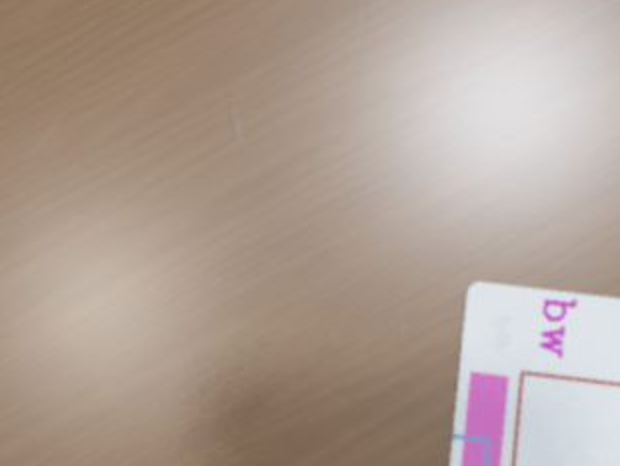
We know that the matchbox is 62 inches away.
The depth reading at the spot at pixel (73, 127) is 11 inches.
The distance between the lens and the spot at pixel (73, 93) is 11 inches.
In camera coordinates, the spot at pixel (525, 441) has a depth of 11 inches.
